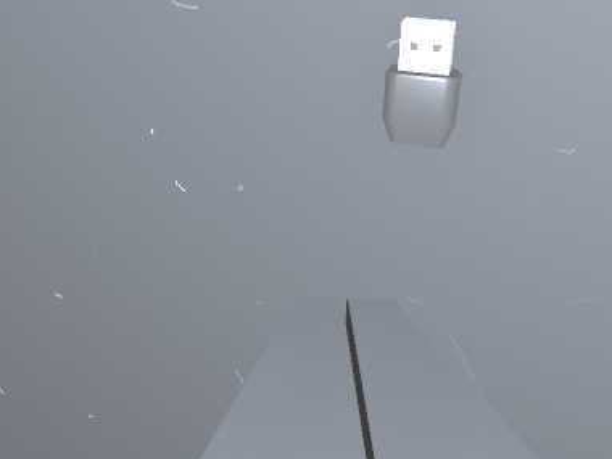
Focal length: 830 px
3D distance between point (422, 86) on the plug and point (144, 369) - 137 millimetres
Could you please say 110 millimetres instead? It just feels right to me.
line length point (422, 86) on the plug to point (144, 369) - 137 millimetres
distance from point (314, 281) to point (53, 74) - 96 millimetres
